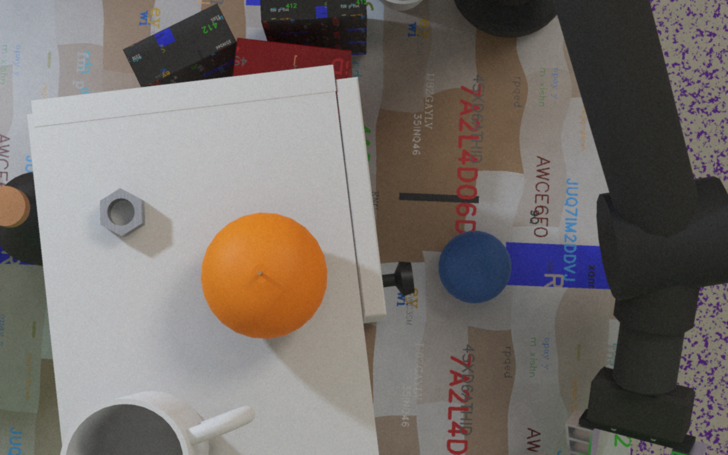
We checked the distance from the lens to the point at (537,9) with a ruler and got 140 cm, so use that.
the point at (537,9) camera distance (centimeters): 140
